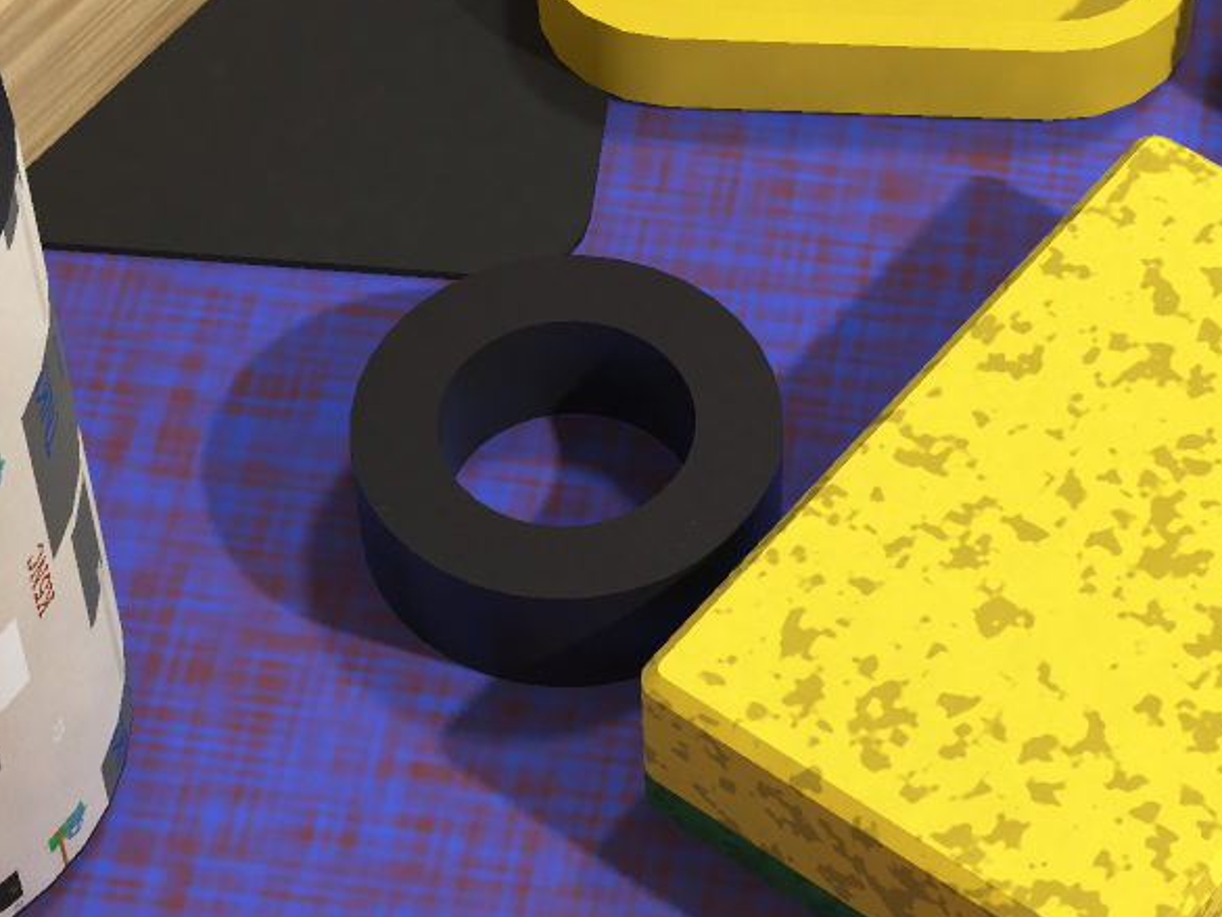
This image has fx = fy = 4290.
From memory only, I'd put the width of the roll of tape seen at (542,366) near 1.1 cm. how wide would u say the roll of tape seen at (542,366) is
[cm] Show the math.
Depth ≈ 52.5 cm
Opposite edges: (354, 471), (782, 471)
Apparent size = 782 − 354 = 428 px
Physical size = depth × apparent size / focal length = 52.5 × 428 / 4290 = 5.2 cm
